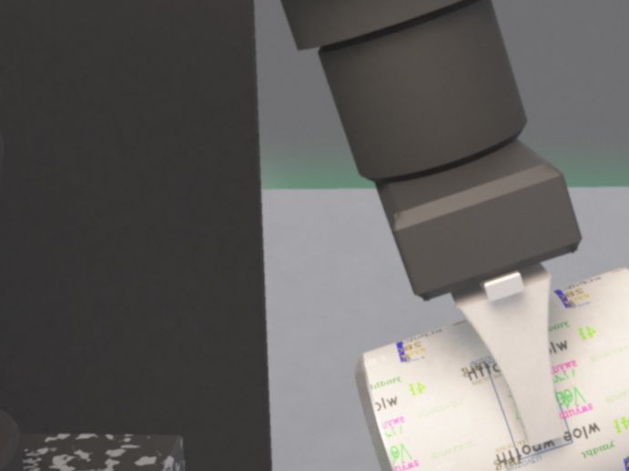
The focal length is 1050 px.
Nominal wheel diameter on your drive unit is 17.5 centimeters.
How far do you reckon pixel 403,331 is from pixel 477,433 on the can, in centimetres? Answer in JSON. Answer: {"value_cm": 288.8}
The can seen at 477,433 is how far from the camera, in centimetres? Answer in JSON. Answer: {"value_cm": 34.9}
